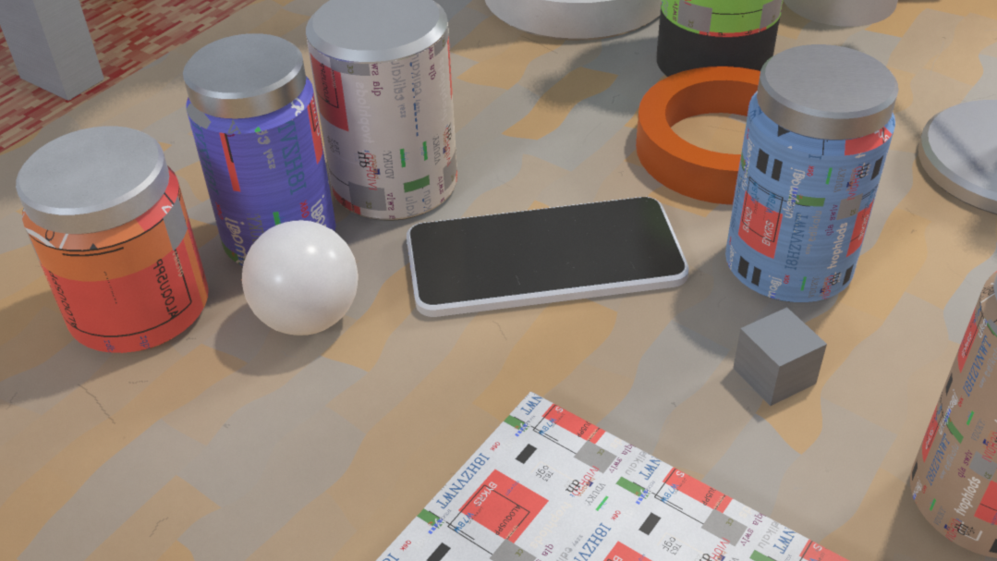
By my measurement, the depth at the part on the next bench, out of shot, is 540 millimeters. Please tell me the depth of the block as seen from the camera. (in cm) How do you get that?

Actual size: about 4.1 cm
Edges: (748, 325), (809, 386)
Apparent size = sqrt((809 - 748)^2 + (386 - 325)^2) = 86 px
Focal length: about 1060 px
Distance from the camera = focal length * actual size / apparent size = 1060 * 4.1 / 86 = 50.5 cm
